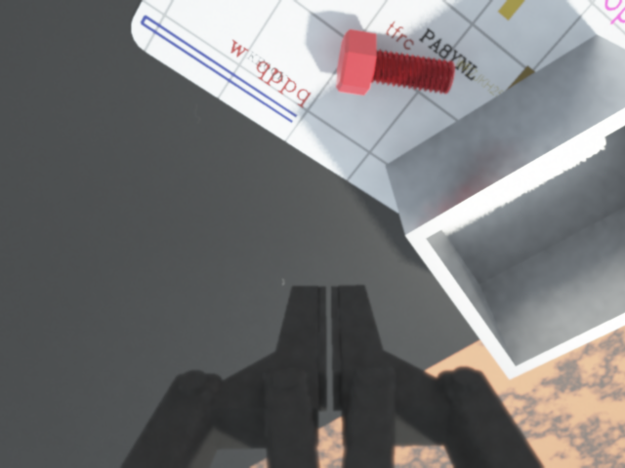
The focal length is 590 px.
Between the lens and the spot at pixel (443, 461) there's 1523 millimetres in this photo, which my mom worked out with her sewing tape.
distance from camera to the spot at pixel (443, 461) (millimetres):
1523
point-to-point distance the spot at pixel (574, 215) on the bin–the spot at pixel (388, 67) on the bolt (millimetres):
186
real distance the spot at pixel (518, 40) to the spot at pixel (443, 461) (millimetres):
1380
